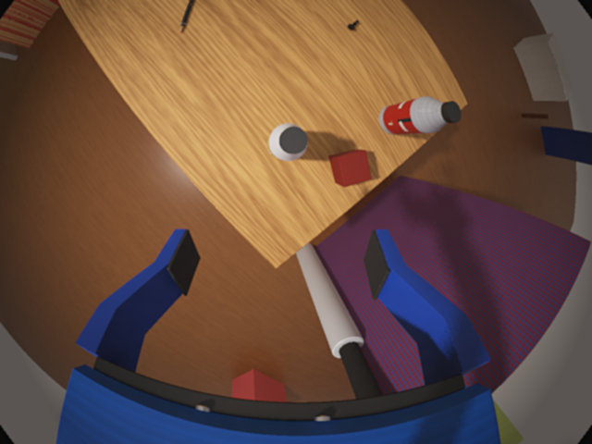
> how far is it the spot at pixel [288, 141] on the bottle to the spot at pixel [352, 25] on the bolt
approx. 30.7 cm
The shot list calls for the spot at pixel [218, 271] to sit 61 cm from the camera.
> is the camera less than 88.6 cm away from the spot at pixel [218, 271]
no
